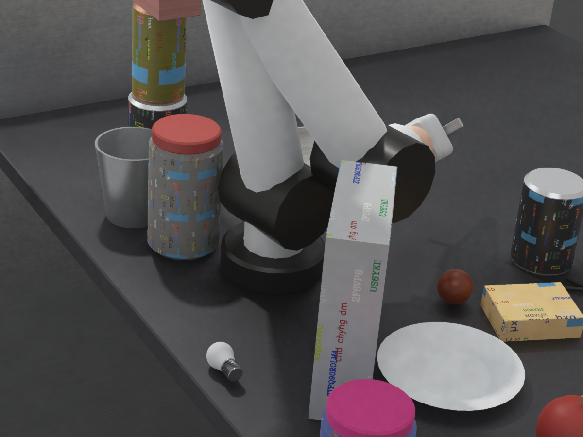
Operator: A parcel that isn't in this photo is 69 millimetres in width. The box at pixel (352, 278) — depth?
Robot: 1128 millimetres.
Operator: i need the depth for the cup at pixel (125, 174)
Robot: 1454 millimetres.
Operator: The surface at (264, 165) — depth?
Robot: 1327 millimetres.
